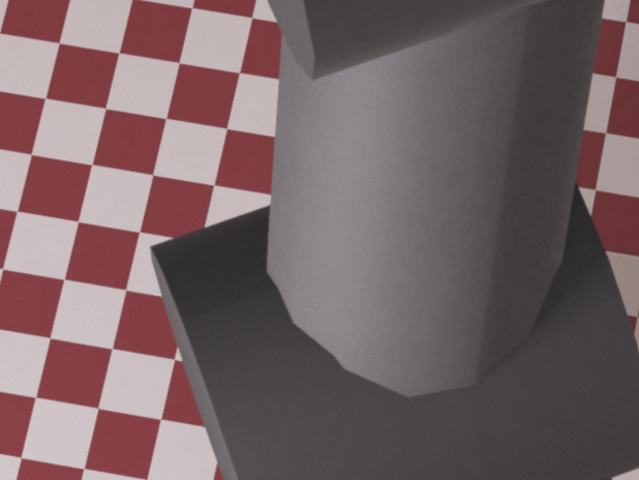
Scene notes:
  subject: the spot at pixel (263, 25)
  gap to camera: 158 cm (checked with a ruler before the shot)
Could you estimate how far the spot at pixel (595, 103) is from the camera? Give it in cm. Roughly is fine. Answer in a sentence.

Along the camera's viewing axis, the spot at pixel (595, 103) is 156 cm out.

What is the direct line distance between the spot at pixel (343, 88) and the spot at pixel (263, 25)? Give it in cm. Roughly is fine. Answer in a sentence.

From the spot at pixel (343, 88) to the spot at pixel (263, 25) it is 80 cm.

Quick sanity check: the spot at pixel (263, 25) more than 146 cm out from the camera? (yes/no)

yes

